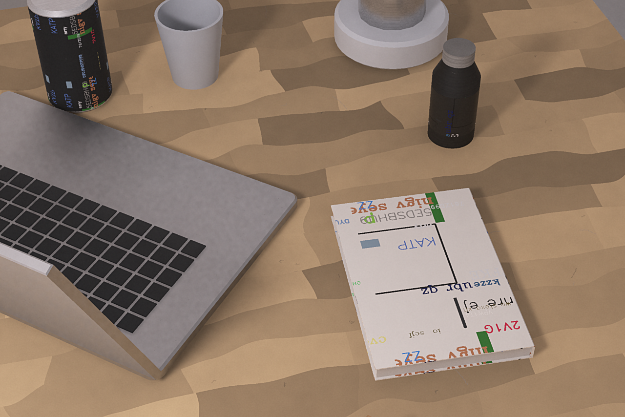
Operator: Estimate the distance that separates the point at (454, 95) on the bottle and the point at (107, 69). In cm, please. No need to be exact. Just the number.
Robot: 35
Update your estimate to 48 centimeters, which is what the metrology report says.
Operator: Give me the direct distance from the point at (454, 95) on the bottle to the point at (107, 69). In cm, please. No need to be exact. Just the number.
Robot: 48
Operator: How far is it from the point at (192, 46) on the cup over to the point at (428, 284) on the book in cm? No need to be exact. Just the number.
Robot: 49
